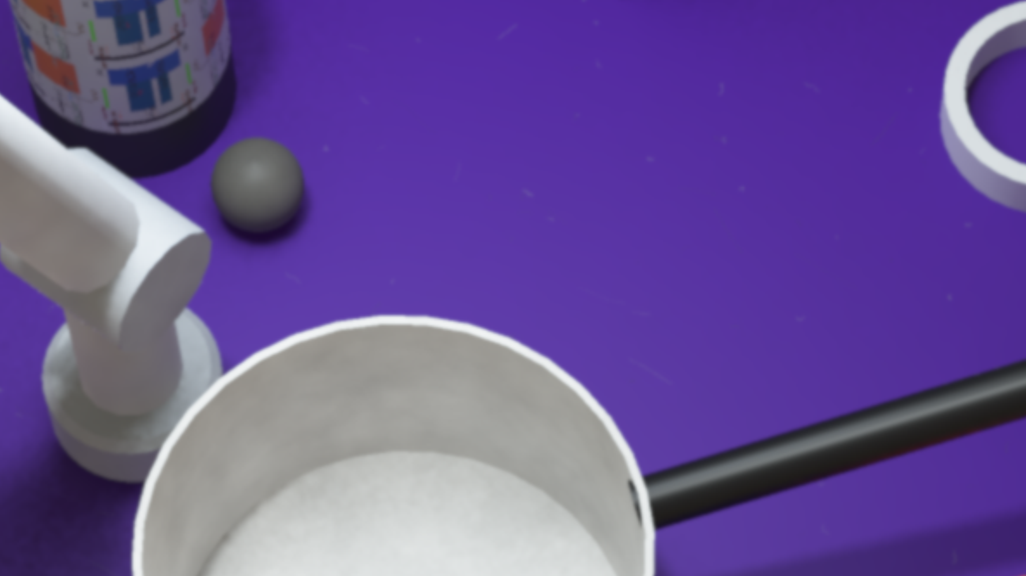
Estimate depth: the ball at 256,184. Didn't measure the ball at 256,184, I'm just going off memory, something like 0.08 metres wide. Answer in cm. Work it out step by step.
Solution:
True span ~ 3.8 cm
Endpoints: (211, 184), (303, 184)
Span in the image = 303 - 211 = 92 px
Focal length ~ 4310 px
Depth = focal length * true span / span in the image = 4310 * 3.8 / 92 = 178.0 cm
